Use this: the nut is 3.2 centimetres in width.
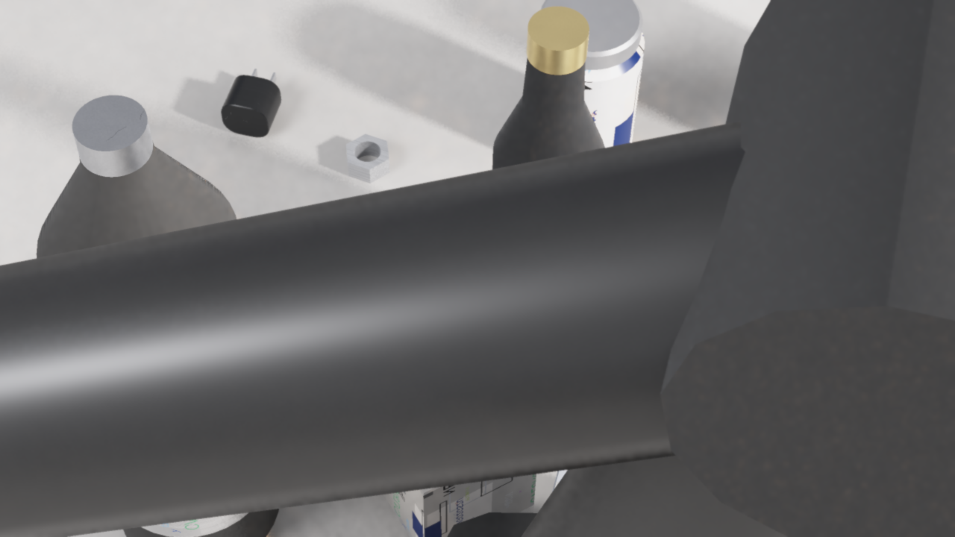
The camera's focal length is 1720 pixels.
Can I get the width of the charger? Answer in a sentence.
The charger has a width of 4.1 centimetres.
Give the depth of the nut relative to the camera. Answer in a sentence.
The nut sits 136 centimetres from the camera.
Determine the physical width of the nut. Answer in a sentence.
In reality, the nut is 3.2 centimetres wide.
